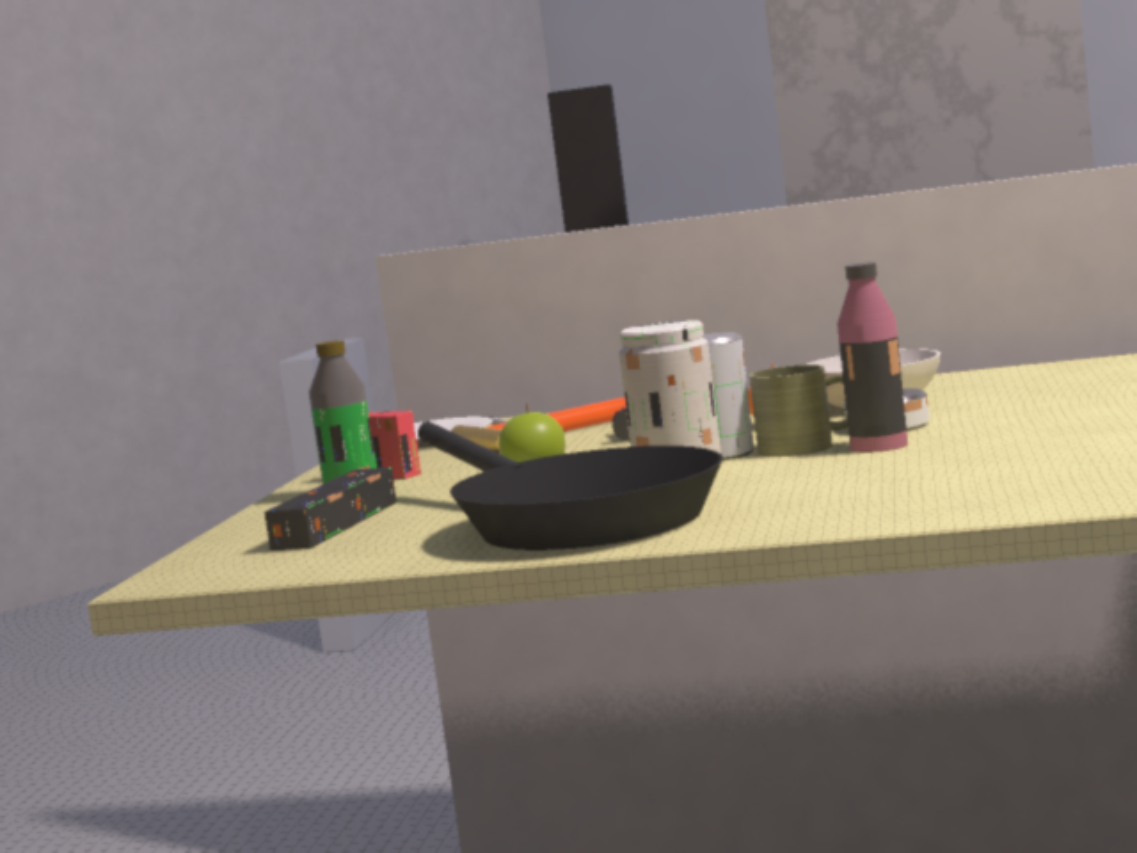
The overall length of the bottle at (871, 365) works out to 0.18 m.
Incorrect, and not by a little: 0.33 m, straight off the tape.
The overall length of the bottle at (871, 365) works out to 0.33 m.
